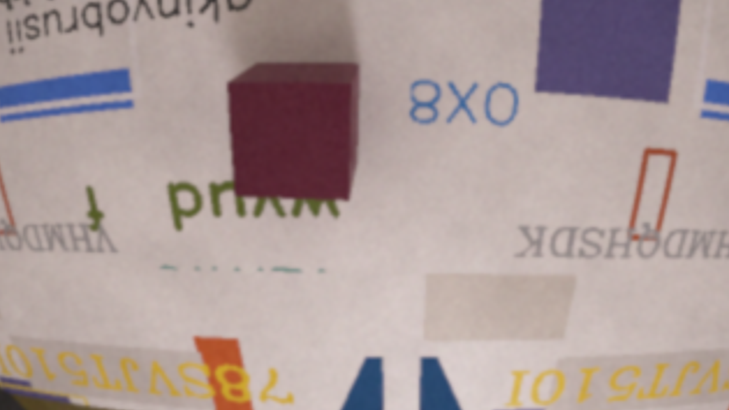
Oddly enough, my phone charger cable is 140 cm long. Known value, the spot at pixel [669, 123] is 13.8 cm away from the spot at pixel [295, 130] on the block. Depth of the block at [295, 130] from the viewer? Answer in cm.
15.3 cm from the camera.
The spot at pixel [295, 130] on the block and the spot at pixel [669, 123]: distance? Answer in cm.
13.8 cm, as you mentioned.
